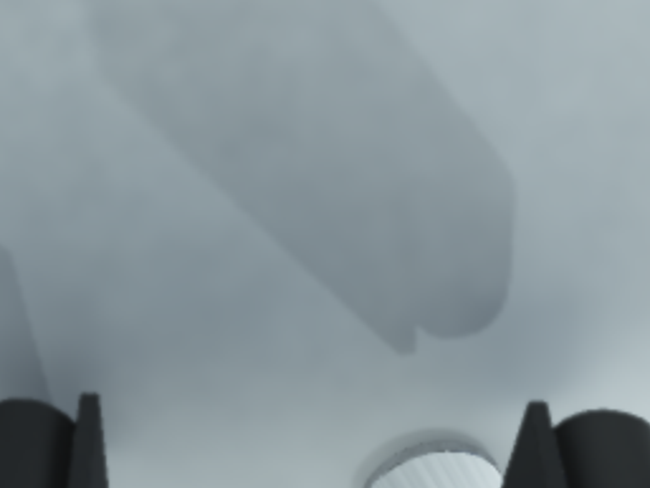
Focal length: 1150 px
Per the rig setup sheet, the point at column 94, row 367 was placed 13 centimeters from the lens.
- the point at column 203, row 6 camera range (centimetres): 10.8
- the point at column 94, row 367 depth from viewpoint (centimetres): 13
